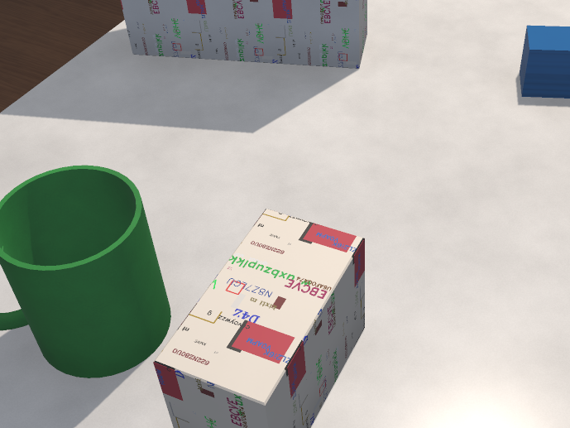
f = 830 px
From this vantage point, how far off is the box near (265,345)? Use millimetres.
Looks like 377mm.
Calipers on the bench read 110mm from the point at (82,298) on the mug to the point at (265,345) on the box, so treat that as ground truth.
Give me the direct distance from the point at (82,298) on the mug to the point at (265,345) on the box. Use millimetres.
It's 110mm, as stated.
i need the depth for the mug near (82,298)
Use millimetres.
It's 447mm away.
